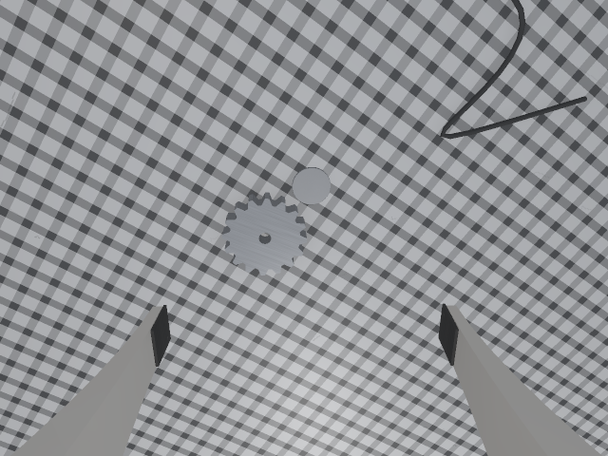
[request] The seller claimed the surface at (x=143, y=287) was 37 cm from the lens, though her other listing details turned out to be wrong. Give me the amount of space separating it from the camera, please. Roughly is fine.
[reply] The depth is 31 cm.
